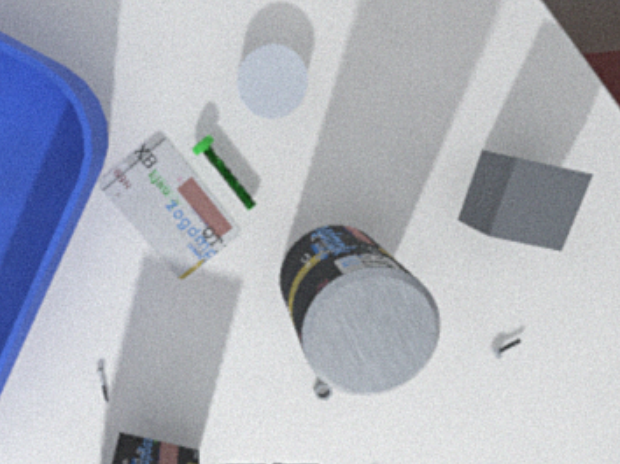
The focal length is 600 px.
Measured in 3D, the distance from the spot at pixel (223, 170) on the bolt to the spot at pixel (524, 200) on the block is 182 mm.
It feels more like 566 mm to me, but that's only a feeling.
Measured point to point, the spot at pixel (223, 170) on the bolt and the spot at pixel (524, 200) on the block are 182 mm apart.
